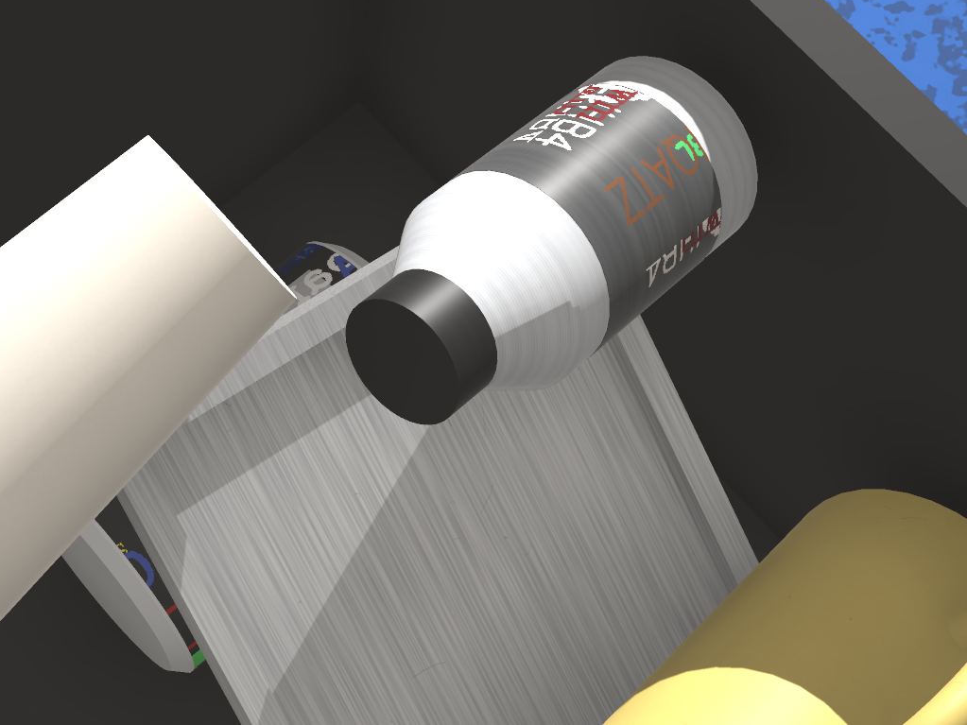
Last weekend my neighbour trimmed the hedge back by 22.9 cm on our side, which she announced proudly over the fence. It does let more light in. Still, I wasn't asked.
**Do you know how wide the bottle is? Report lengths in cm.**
4.7

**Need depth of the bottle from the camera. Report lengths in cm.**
47.5

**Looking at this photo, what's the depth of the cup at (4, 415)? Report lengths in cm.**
45.6

